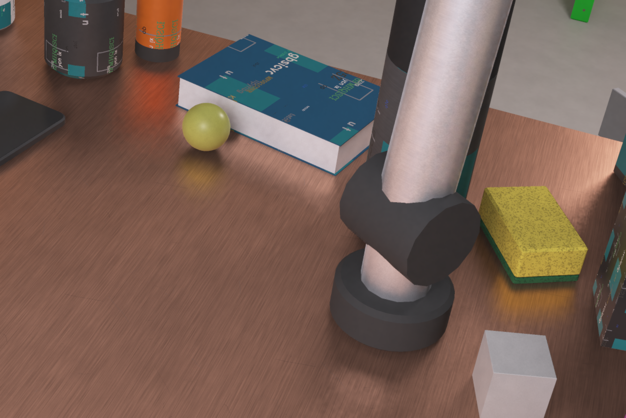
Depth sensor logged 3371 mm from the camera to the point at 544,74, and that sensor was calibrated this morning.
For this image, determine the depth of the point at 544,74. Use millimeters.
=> 3371
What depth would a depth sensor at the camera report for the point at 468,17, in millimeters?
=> 926
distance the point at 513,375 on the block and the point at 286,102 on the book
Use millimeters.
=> 499
